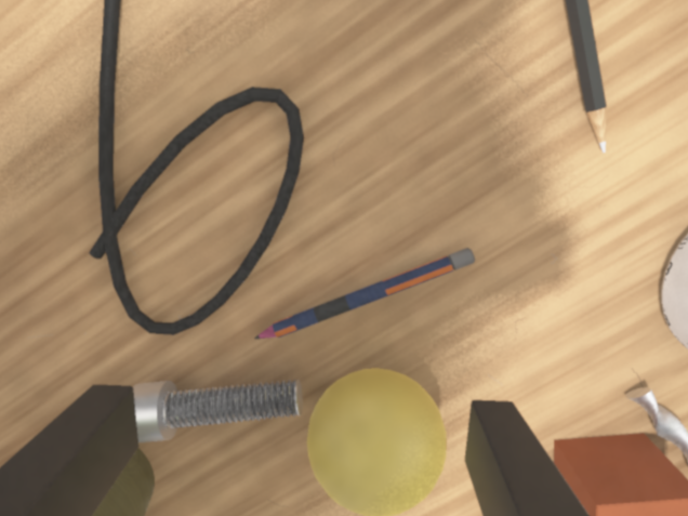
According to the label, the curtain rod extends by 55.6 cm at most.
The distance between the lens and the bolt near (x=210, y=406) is 20.3 cm.
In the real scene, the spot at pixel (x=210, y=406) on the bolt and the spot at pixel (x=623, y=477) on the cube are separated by 17.4 cm, point to point.
